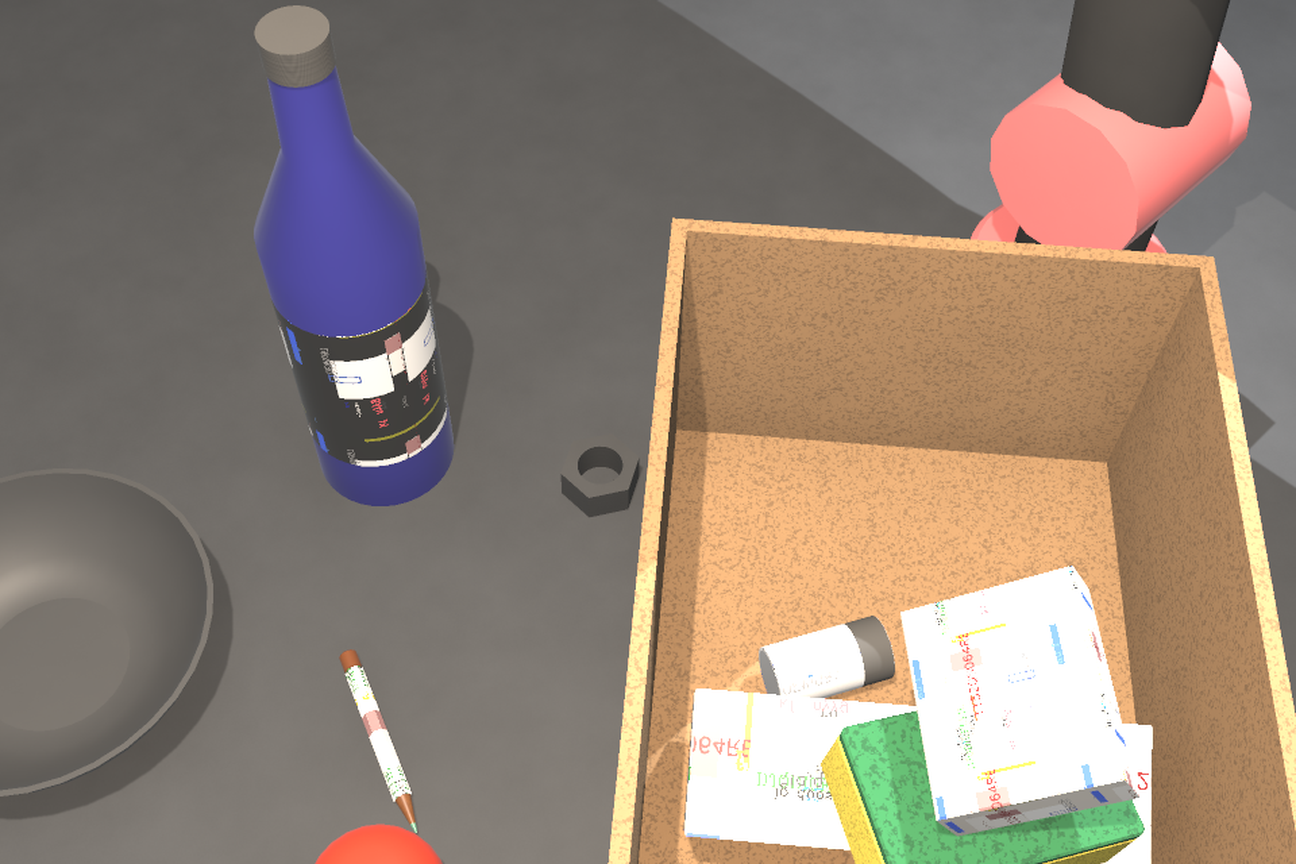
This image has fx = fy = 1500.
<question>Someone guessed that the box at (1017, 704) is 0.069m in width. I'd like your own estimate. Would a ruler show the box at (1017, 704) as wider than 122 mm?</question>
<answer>No.</answer>
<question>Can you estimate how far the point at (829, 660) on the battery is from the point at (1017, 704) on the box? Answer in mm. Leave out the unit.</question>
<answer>158</answer>
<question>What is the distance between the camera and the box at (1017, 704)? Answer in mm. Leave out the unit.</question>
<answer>595</answer>
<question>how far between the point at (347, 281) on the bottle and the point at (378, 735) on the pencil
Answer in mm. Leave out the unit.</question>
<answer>228</answer>
